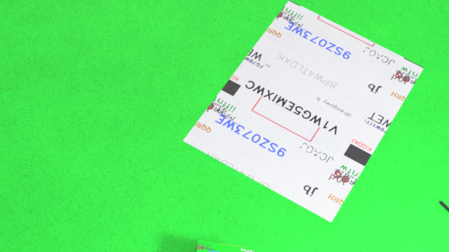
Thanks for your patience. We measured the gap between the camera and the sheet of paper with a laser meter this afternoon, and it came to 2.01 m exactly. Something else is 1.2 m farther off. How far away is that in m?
3.21
